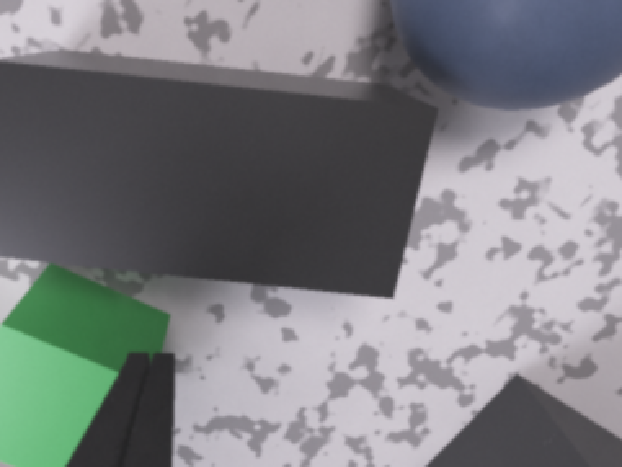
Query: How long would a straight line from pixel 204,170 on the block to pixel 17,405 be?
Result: 9.6 cm.
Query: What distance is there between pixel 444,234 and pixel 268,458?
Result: 11.3 cm.
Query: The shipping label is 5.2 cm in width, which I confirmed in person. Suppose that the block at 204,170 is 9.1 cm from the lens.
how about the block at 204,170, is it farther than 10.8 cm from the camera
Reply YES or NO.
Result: NO.
